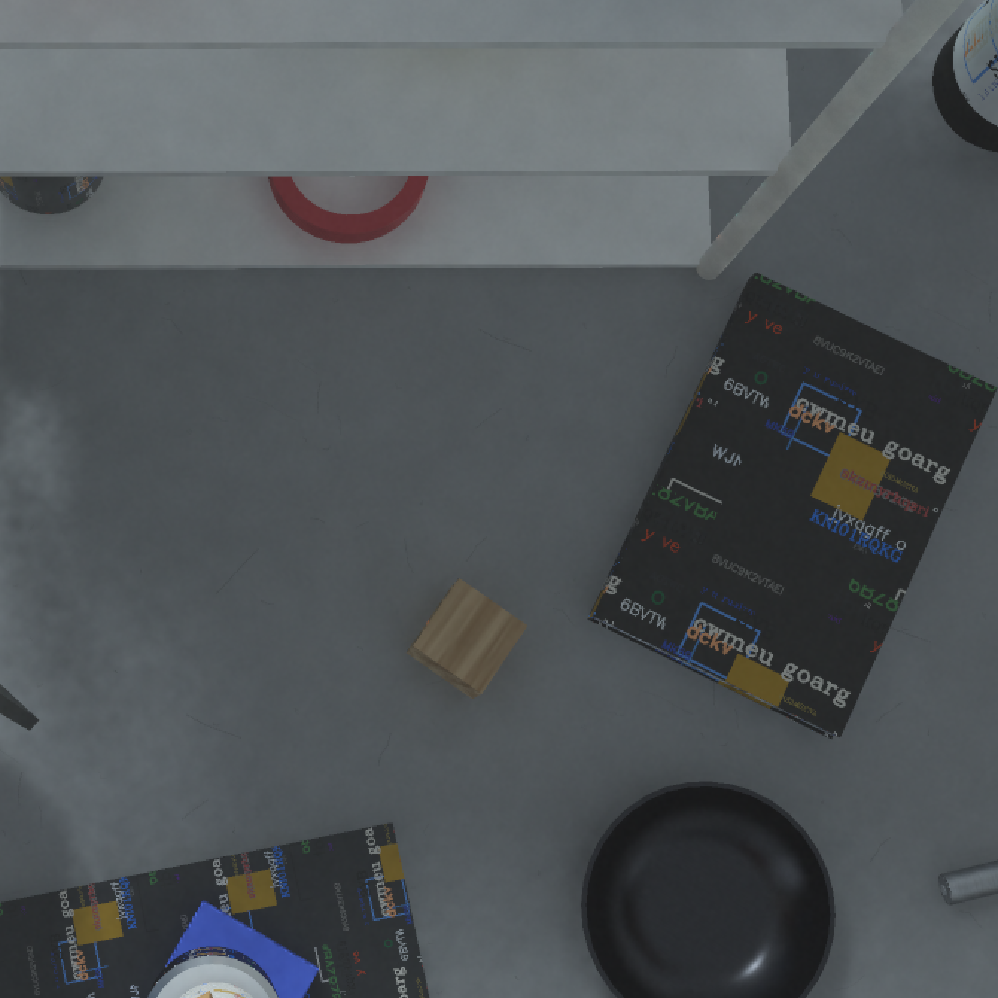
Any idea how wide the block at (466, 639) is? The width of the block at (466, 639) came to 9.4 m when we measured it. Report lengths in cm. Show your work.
9.4 m can't be right, so I'll go by the picture.
Depth ≈ 129.6 cm
Edge pixels: (432, 615), (501, 663)
Size in pixels = √((501 - 432)² + (663 - 615)²) = 84 px
Focal length ≈ 2260 px
Real size = depth · size in pixels / focal length = 129.6 · 84 / 2260 = 4.8 cm
